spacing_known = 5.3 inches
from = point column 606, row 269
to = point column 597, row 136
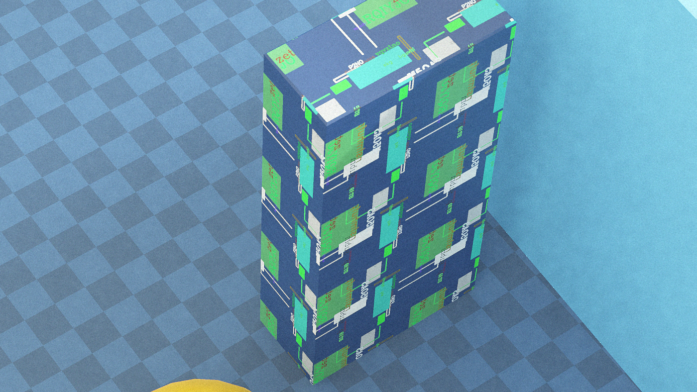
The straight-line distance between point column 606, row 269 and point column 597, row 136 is 5.3 inches.
